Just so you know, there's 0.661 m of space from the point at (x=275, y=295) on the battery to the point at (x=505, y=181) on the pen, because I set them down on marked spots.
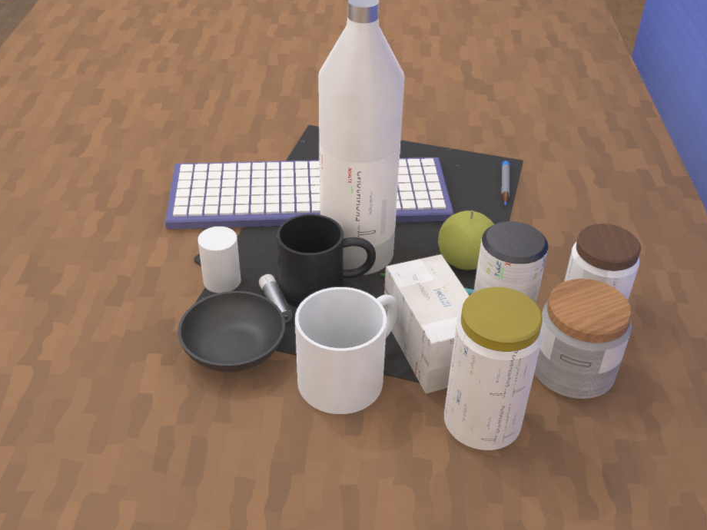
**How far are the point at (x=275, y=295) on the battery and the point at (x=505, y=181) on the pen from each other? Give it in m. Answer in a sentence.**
Measured in 3D, the distance from the point at (x=275, y=295) on the battery to the point at (x=505, y=181) on the pen is 0.661 m.

